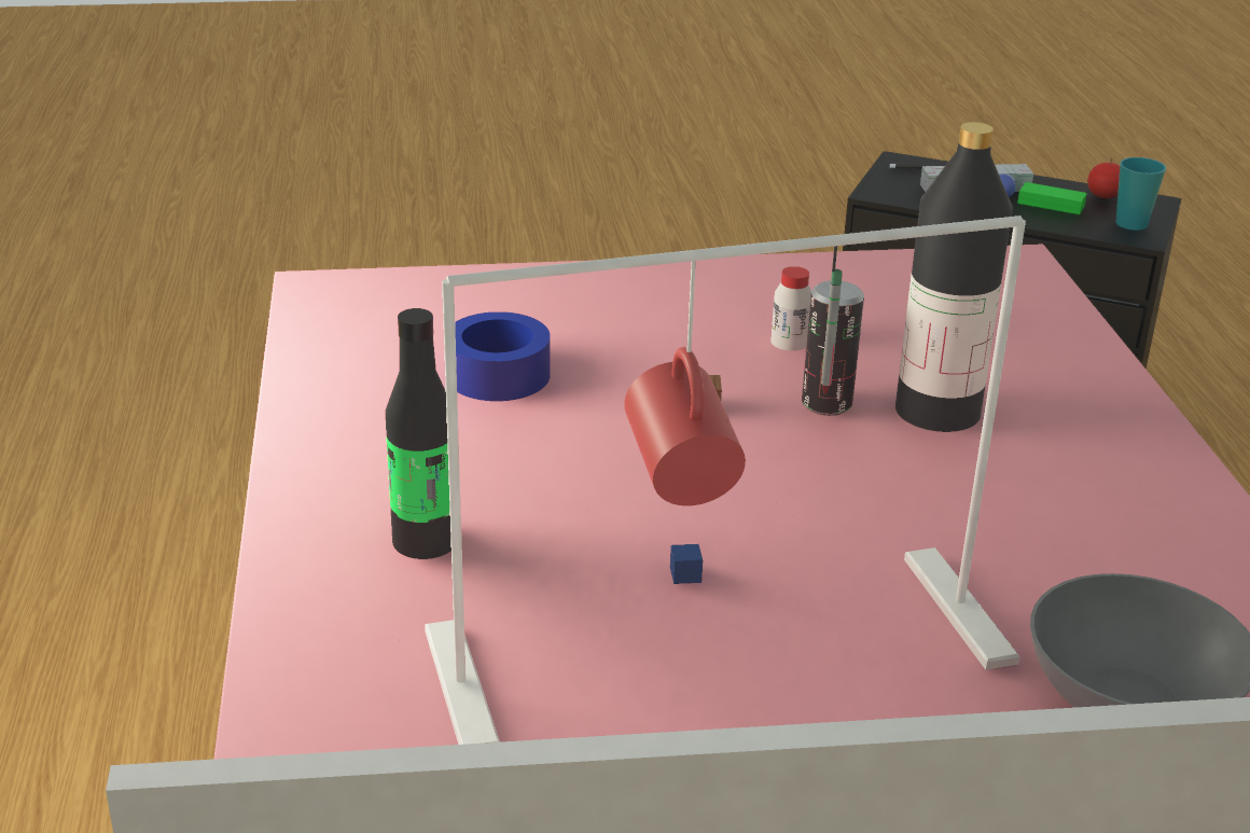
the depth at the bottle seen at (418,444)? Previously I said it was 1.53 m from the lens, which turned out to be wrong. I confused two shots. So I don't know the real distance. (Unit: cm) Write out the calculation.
Actual span ≈ 5.3 cm
Edge pixels: (386, 435), (446, 432)
Span in pixels = sqrt((446 - 386)^2 + (435 - 432)^2) = 60 px
Focal length ≈ 1660 px
Distance = focal length * actual span / span in pixels = 1660 * 5.3 / 60 = 146.6 cm
